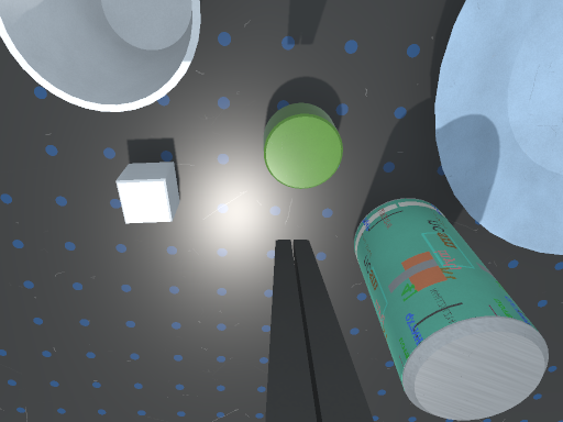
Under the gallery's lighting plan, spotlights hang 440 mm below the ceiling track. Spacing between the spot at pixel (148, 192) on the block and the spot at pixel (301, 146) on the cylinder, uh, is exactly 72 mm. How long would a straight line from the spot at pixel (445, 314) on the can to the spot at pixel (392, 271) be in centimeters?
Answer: 3.5 centimetres
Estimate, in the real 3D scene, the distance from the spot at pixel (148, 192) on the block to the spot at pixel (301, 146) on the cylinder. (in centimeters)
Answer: 7.2 centimetres
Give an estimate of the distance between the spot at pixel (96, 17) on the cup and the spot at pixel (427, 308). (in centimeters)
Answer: 16.9 centimetres
